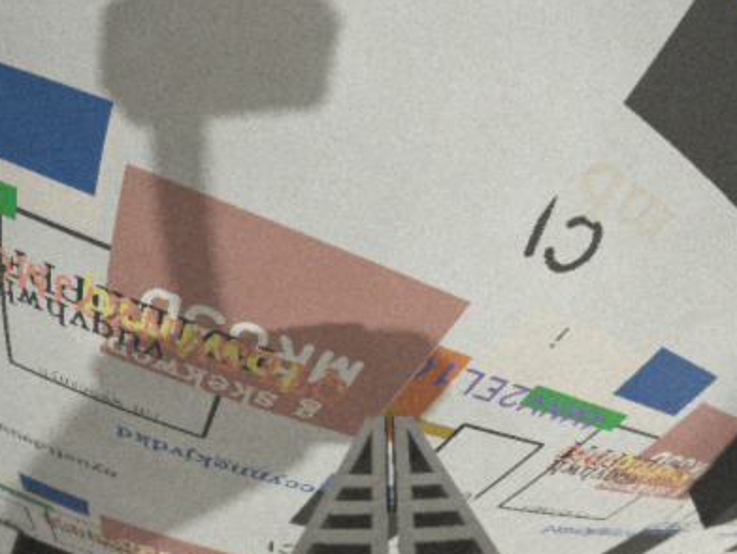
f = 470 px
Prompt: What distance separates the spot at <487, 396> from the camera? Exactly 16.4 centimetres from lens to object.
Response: 16.4 centimetres.

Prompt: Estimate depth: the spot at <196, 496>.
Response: 21.2 centimetres.

